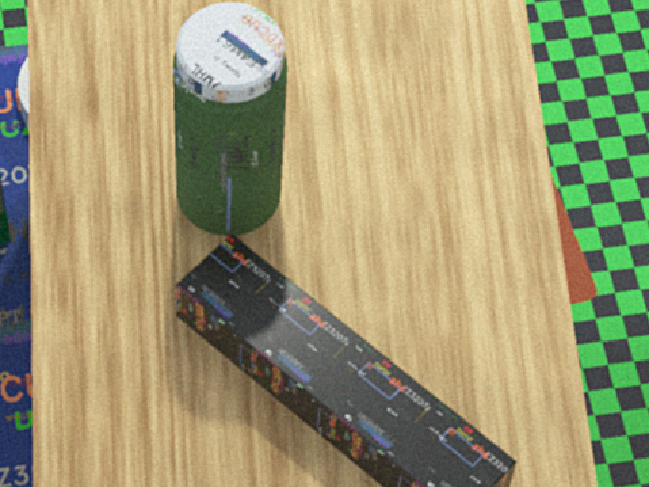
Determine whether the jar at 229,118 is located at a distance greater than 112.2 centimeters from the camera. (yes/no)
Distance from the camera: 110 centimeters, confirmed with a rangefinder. no
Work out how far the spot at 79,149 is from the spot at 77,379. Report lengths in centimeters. 14.7 centimeters
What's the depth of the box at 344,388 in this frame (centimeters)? 111.9 centimeters.
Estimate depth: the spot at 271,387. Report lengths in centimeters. Depth: 114.7 centimeters.
